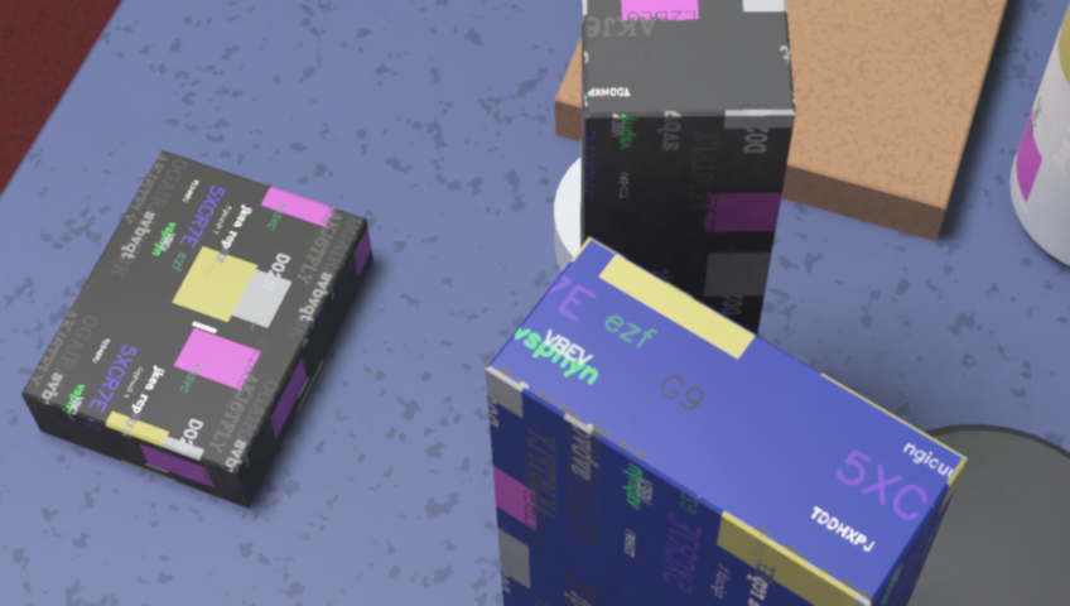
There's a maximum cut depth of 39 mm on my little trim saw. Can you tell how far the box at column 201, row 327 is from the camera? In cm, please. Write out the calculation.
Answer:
Physical size ≈ 7.2 cm
Edge pixels: (94, 269), (312, 379)
Size in the image = √((312 − 94)² + (379 − 269)²) = 244 px
Focal length ≈ 2040 px
Distance from the camera = focal length × physical size ÷ size in the image = 2040 × 7.2 ÷ 244 = 60.2 cm
